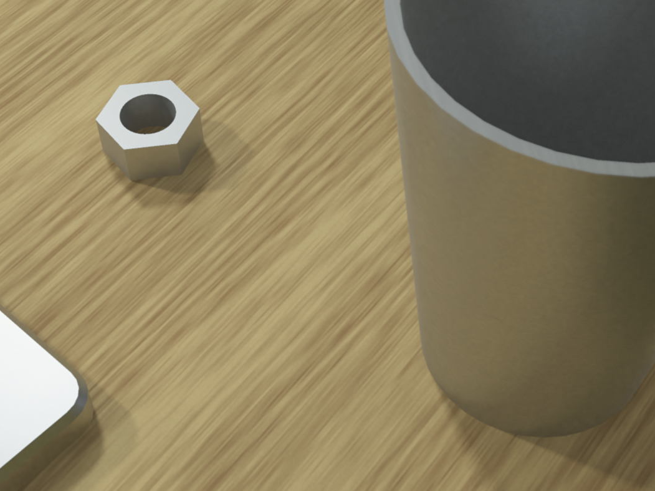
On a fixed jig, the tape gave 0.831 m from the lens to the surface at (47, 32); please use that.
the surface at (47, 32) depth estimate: 0.831 m.
